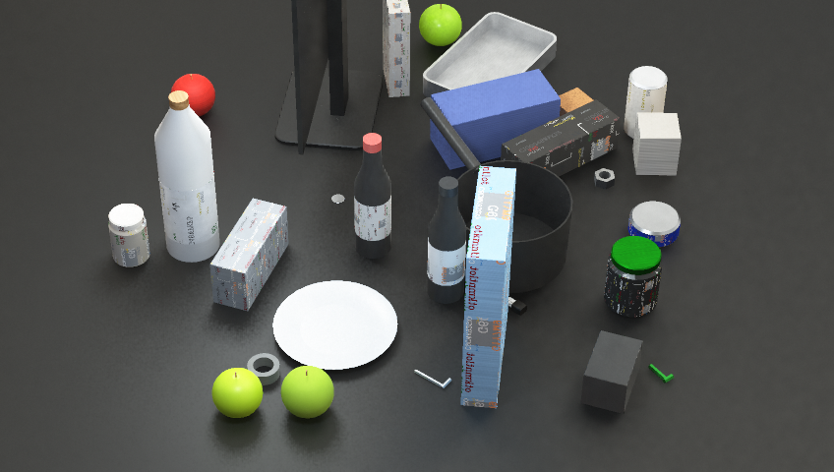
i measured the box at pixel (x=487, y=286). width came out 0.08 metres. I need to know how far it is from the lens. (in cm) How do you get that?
Real size ≈ 8.0 cm (as stated)
Edge pixels: (465, 285), (509, 288)
Size in pixels = √((509 − 465)² + (288 − 285)²) = 44 px
Focal length ≈ 1820 px
Distance = focal length × real size / size in pixels = 1820 × 8.0 / 44 = 330.9 cm
